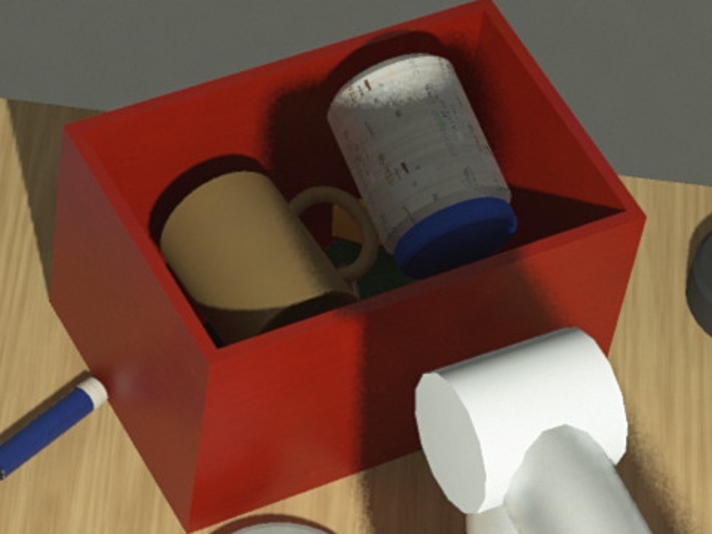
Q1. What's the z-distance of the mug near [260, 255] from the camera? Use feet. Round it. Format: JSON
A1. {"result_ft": 7}

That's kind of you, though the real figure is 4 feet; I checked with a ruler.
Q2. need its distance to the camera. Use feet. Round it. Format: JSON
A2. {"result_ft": 4}

